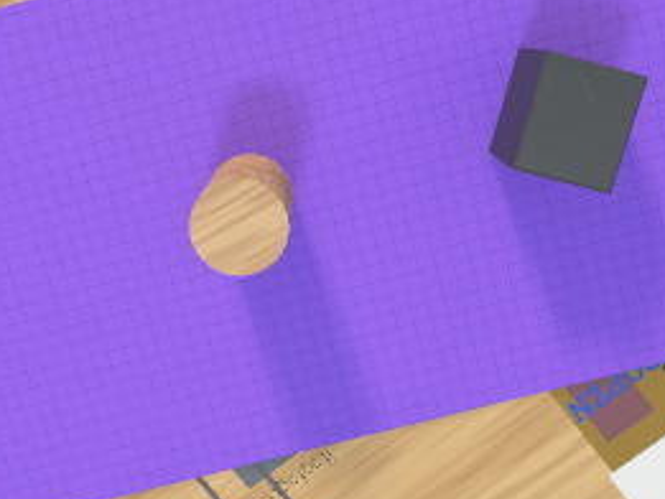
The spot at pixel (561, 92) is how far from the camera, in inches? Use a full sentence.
The camera is separated from the spot at pixel (561, 92) by 16.8 inches.

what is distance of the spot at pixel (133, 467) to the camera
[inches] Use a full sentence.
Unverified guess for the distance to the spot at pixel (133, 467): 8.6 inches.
The depth of the spot at pixel (133, 467) is 20.7 inches.

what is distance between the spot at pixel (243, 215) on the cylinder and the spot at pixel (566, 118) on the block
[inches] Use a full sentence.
The vector from the spot at pixel (243, 215) on the cylinder to the spot at pixel (566, 118) on the block has a length of 5.5 inches.

